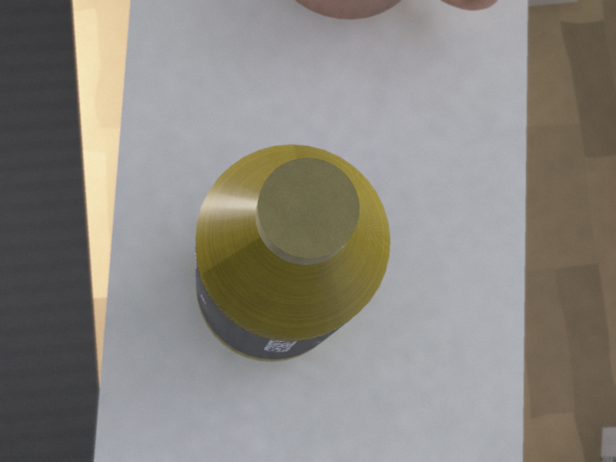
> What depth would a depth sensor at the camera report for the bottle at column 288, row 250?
0.331 m.
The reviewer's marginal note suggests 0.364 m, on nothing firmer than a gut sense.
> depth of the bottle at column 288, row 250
0.331 m.
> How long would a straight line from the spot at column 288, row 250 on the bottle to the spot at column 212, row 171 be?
0.19 m.
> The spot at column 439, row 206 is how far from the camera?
0.521 m.
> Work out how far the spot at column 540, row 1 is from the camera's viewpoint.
1.258 m.
